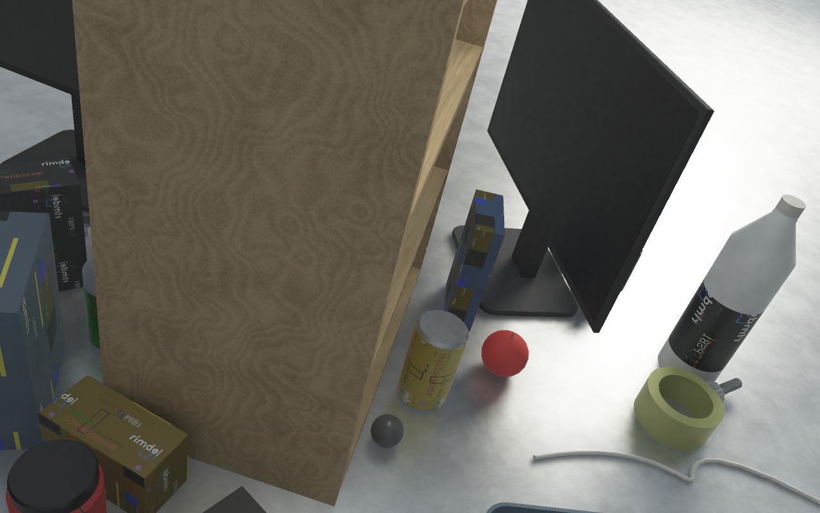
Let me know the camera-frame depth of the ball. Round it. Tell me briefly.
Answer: The camera is separated from the ball by 83 cm.
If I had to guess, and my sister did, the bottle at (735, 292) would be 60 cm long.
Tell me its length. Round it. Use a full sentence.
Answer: The overall length of the bottle at (735, 292) works out to 29 cm.
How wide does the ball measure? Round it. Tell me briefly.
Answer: The width of the ball is 4 cm.
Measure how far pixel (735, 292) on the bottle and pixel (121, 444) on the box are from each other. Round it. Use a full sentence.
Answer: A straight line from pixel (735, 292) on the bottle to pixel (121, 444) on the box would be 77 cm long.
